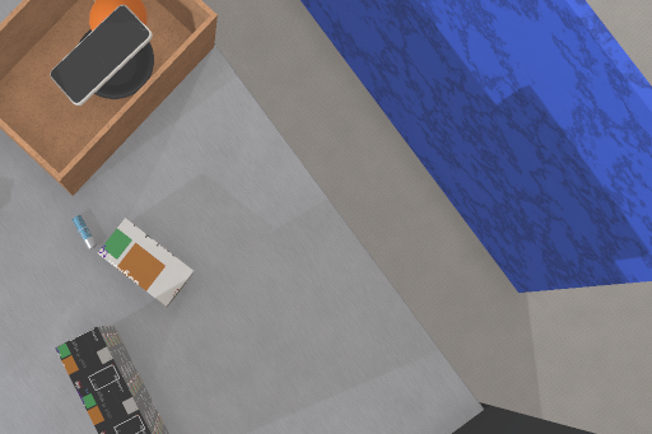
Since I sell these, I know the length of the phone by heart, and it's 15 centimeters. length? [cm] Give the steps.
Real size ~ 15.0 cm (from the question)
Answer: 15.0 cm
